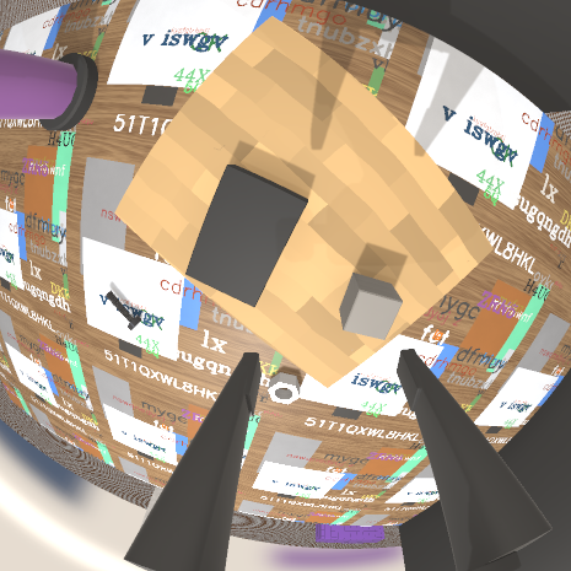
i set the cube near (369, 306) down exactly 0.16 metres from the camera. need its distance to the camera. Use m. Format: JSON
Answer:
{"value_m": 0.16}
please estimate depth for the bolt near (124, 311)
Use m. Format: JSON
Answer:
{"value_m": 0.204}
